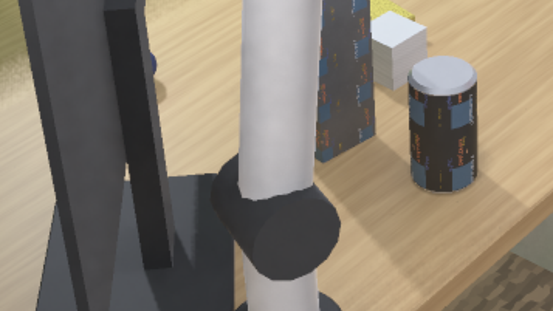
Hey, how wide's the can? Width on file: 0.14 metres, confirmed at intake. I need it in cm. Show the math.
Actual size ~ 14.0 cm (your figure)
So the width is 14.0 cm.
